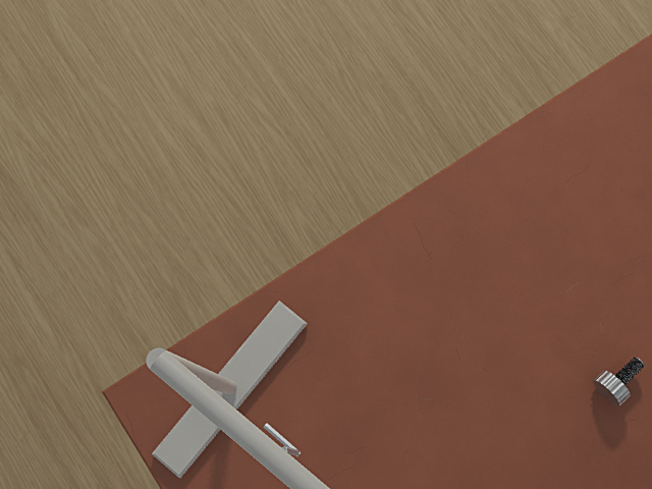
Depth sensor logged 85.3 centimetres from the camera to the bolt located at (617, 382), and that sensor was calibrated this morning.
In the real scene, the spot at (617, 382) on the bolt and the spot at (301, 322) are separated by 31.7 centimetres, point to point.
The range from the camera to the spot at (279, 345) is 87.9 centimetres.
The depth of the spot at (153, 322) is 166.5 centimetres.
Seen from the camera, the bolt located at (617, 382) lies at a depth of 85.3 centimetres.
